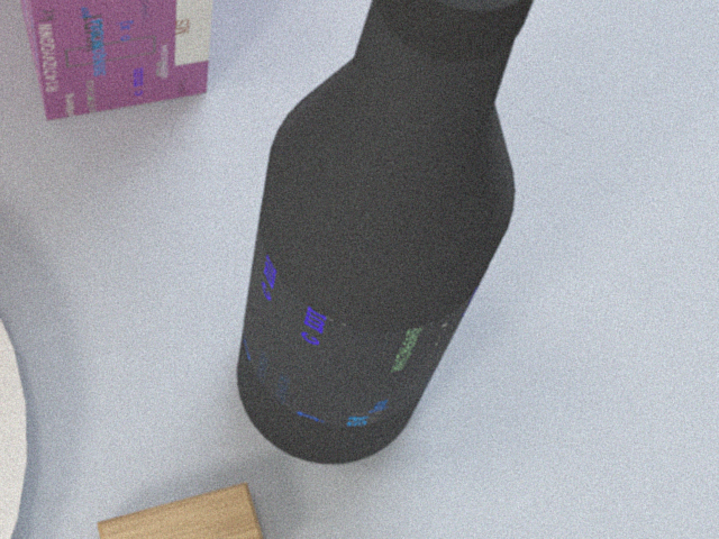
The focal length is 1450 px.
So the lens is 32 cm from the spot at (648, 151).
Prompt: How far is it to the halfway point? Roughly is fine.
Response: Going by the figure you gave, it's 16 cm.

